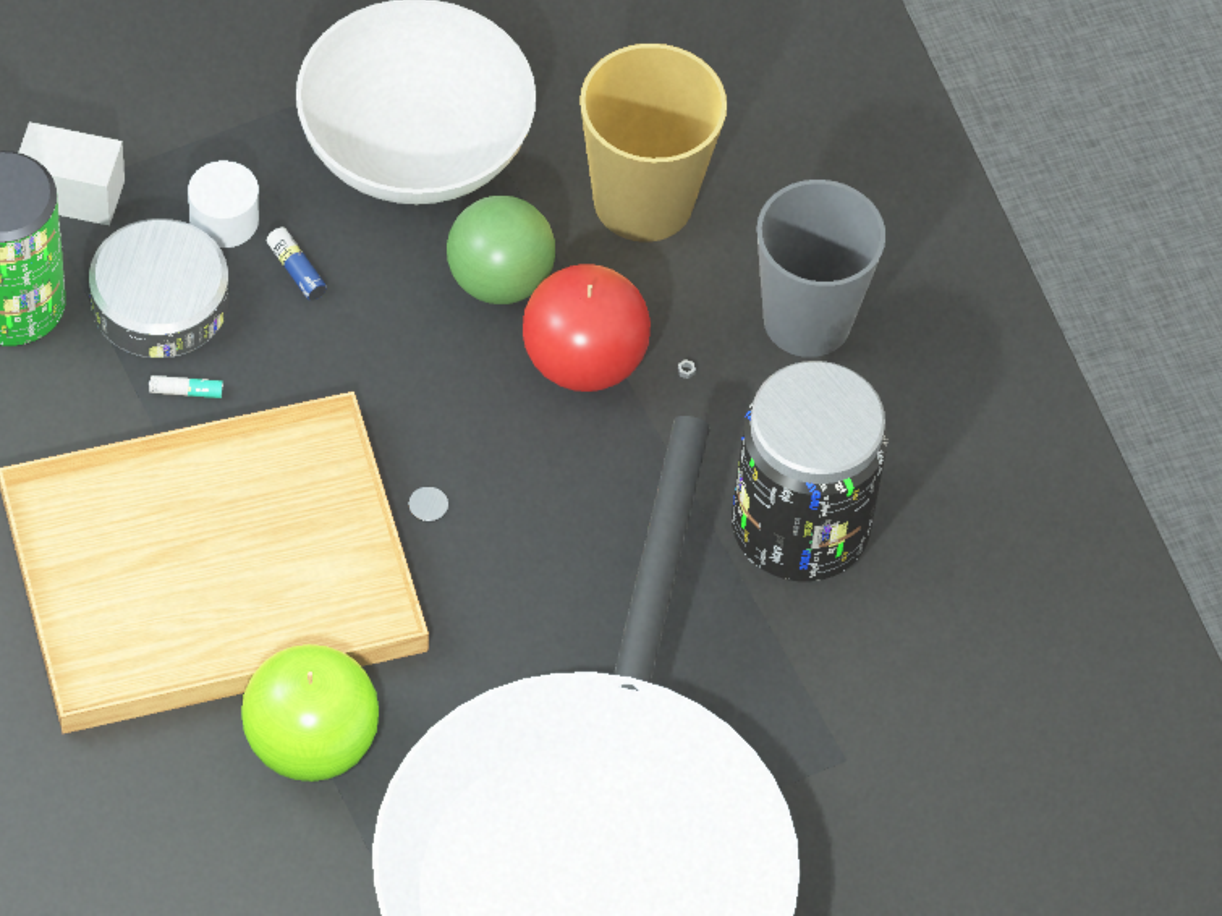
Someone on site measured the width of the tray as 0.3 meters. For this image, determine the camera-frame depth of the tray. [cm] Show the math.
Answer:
True size = 30.0 cm, as given
Edge pixels: (29, 601), (392, 519)
Size in the image = sqrt((392 - 29)^2 + (601 - 519)^2) = 372 px
Focal length: about 4700 px
Depth = focal length * true size / size in the image = 4700 * 30.0 / 372 = 379.0 cm
